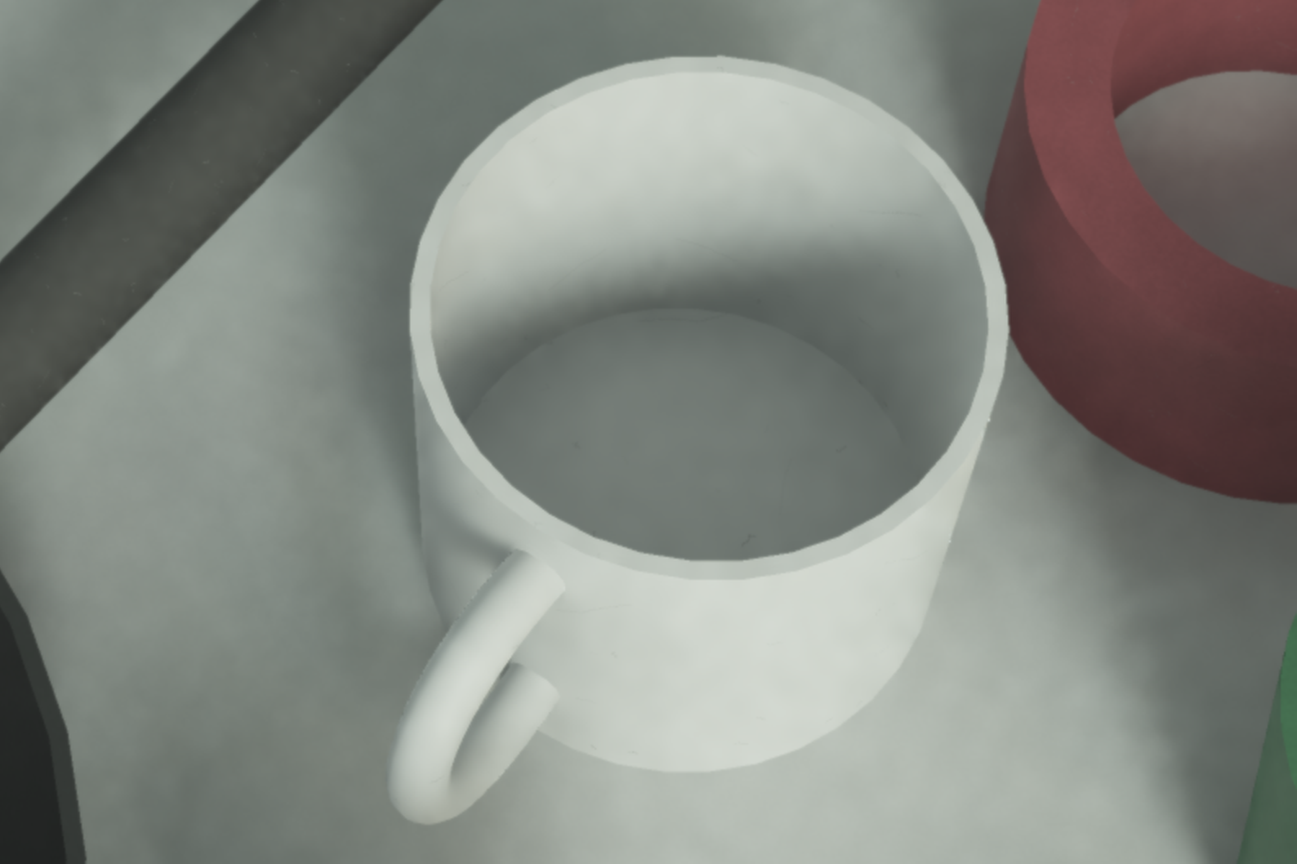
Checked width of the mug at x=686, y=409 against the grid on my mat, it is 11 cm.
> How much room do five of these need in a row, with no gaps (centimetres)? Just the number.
55
